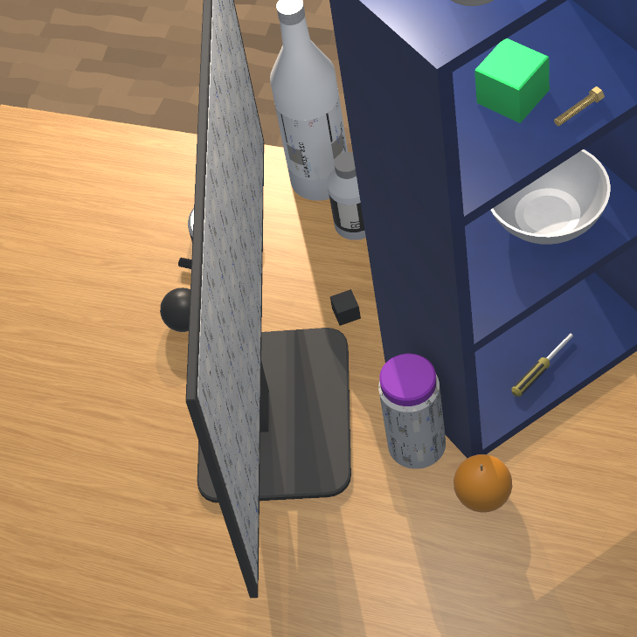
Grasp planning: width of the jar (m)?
0.06 m

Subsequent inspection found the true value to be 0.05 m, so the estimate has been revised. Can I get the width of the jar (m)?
0.05 m

